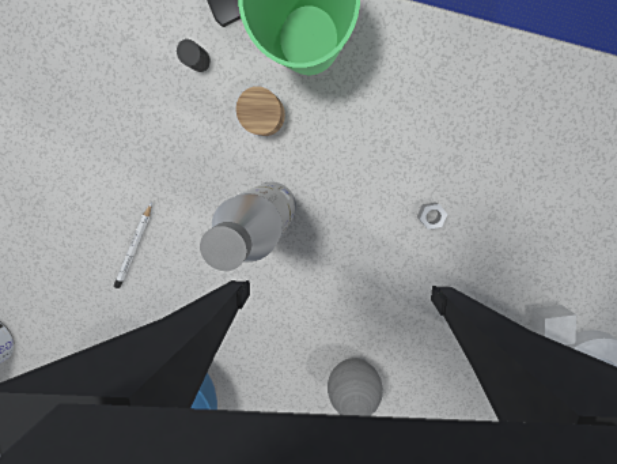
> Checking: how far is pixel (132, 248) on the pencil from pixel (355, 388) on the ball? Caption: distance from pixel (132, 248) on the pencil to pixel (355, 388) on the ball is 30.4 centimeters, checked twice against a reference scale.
It comes to 30.4 centimeters.
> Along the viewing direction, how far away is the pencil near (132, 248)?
That's 36.9 centimeters.
